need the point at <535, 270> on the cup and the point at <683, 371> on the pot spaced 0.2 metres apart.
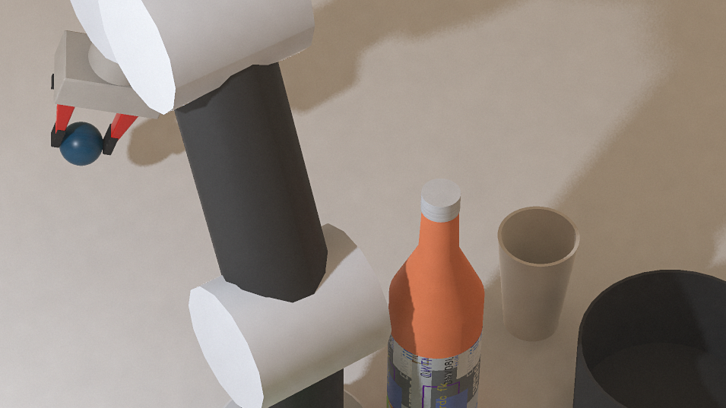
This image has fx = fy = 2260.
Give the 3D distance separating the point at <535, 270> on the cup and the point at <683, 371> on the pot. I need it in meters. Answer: 0.17 metres
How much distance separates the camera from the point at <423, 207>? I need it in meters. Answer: 1.71 metres
